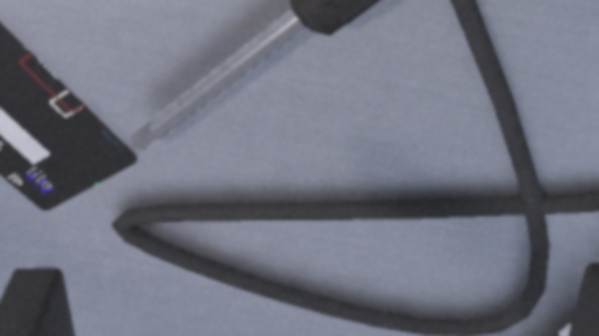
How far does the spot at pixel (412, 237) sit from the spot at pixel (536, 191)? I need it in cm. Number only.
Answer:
5.2
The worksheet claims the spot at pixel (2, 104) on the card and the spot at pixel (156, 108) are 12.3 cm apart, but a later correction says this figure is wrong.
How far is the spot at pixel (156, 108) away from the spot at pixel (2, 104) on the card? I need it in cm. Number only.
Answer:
5.7
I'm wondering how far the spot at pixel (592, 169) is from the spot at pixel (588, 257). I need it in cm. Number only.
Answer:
4.5
